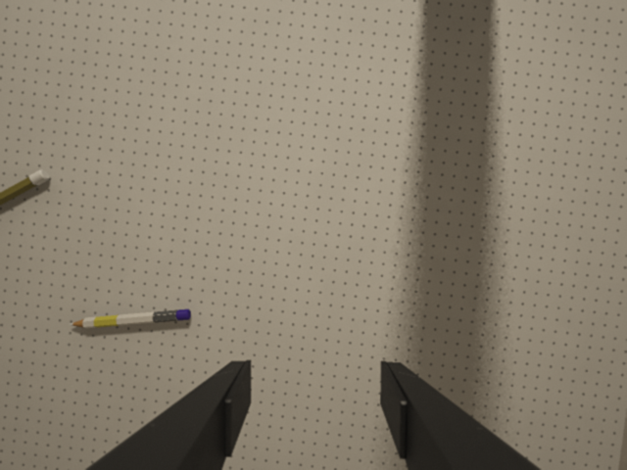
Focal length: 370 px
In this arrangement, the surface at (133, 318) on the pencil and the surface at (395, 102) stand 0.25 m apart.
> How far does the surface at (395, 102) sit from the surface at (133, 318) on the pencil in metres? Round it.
0.25 m
